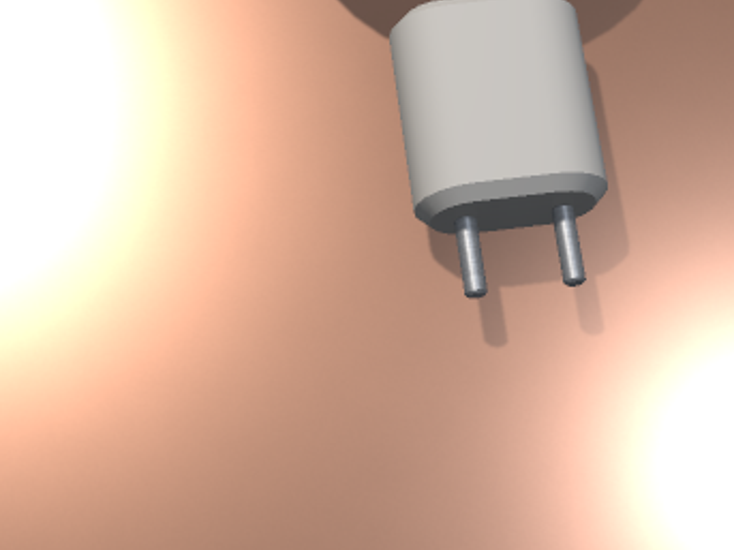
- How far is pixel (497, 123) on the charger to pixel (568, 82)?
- 0.017 meters
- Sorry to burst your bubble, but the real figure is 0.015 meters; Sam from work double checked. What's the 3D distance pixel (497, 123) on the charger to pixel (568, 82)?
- 0.015 meters
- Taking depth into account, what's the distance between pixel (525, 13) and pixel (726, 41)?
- 0.044 meters
